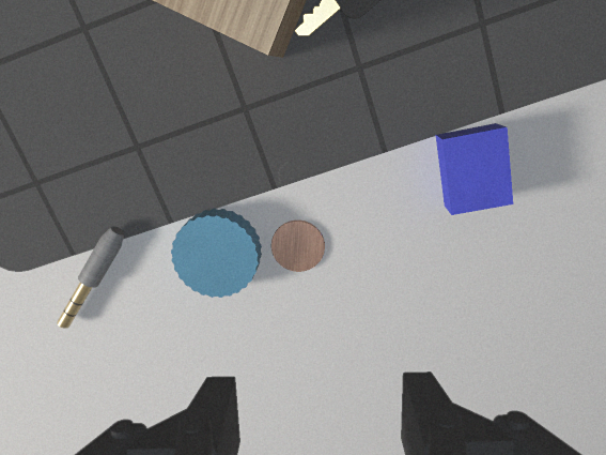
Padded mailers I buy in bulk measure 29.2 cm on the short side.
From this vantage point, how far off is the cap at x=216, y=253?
23.5 cm

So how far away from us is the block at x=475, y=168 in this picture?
21.2 cm

